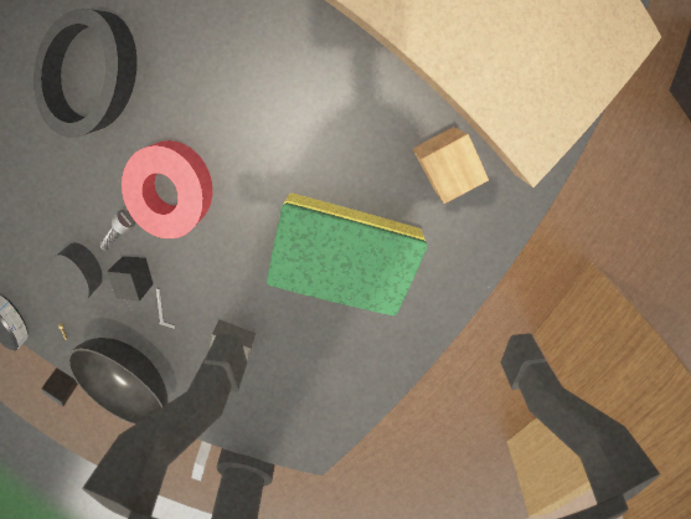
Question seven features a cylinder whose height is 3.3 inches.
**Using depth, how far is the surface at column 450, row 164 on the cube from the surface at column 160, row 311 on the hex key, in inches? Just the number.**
11.1

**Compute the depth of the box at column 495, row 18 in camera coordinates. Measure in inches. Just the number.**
5.6

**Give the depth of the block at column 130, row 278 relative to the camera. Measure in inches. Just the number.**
9.5

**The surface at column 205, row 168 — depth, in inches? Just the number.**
8.7

